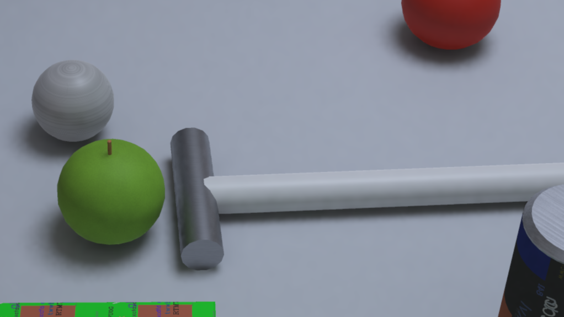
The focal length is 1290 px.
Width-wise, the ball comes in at 55 mm.
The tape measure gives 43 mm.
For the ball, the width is 43 mm.
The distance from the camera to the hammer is 654 mm.
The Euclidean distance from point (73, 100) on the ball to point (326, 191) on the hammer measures 141 mm.
